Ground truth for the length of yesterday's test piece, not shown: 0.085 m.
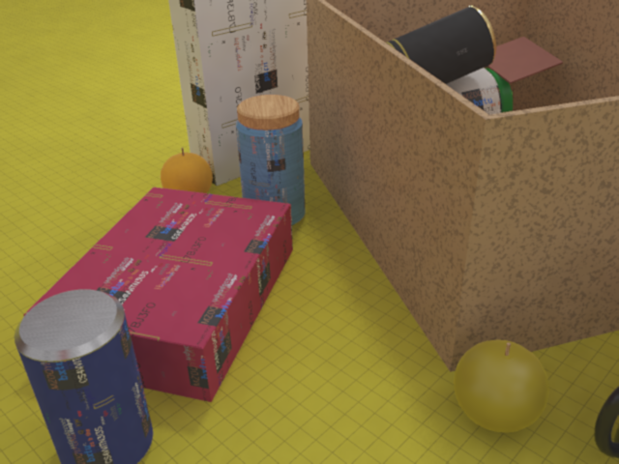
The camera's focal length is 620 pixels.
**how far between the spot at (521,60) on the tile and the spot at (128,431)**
0.589 m

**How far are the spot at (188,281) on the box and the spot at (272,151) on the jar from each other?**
0.18 m

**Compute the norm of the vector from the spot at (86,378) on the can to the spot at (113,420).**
0.044 m

